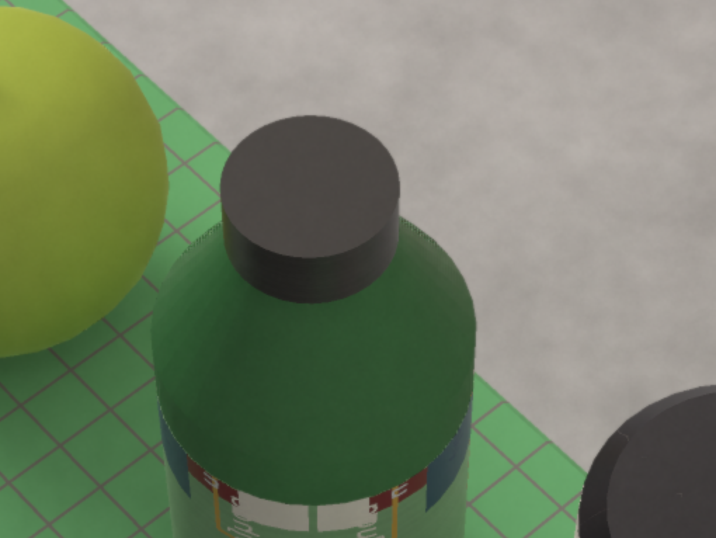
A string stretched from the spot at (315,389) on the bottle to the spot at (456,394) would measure 2.9 cm.
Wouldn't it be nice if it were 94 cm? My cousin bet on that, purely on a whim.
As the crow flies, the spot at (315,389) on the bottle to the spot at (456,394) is 2.9 cm.
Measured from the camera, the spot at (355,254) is 43.1 cm away.
